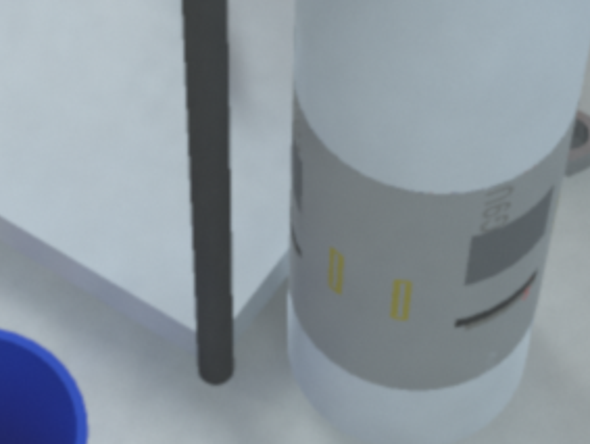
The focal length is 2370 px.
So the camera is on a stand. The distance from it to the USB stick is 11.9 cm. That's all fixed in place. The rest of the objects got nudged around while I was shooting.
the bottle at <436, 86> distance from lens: 57.1 cm.
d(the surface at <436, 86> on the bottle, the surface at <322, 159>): 5.9 cm.
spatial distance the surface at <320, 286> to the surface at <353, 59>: 11.5 cm.
